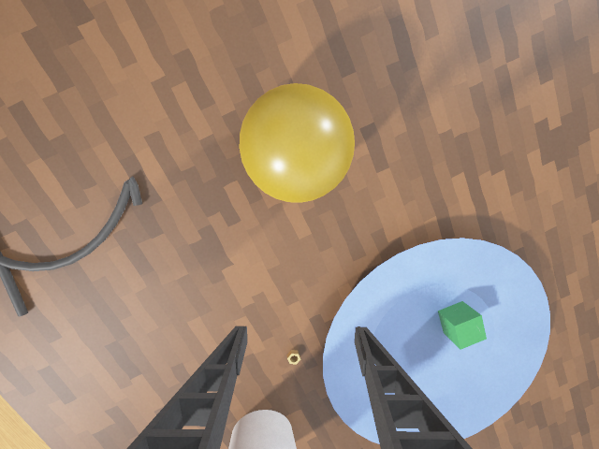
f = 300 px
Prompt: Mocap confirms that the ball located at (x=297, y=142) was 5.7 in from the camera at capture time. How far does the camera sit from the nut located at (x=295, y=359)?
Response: 9.8 in

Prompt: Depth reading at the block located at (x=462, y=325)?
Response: 9.1 in

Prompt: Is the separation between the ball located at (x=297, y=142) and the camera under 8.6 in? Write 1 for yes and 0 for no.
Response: 1

